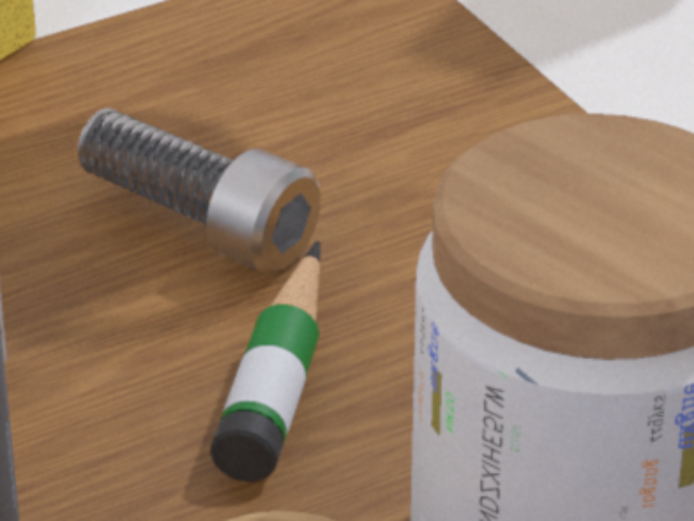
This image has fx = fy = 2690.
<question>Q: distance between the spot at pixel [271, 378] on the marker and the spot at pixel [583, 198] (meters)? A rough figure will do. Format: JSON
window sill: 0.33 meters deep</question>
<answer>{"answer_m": 0.12}</answer>
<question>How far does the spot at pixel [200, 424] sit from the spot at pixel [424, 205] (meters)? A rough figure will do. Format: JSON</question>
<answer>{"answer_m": 0.11}</answer>
